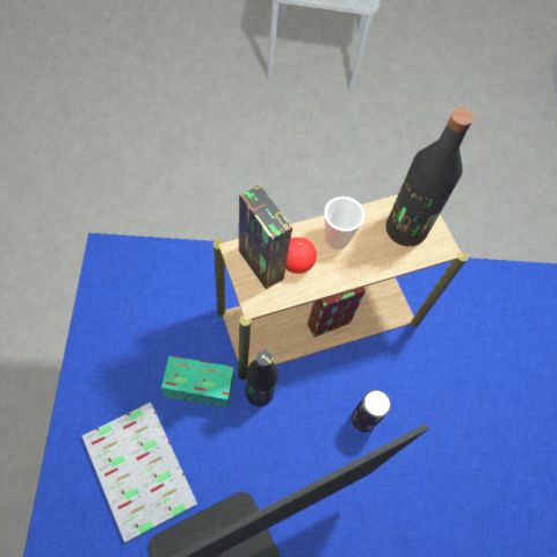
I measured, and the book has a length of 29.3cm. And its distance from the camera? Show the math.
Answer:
True size = 29.3 cm (your figure)
Edge pixels: (114, 420), (161, 522)
Apparent size = √((161 − 114)² + (522 − 420)²) = 112 px
Focal length ≈ 620 px
Distance from the camera = focal length × true size ÷ apparent size = 620 × 29.3 ÷ 112 = 162.2 cm
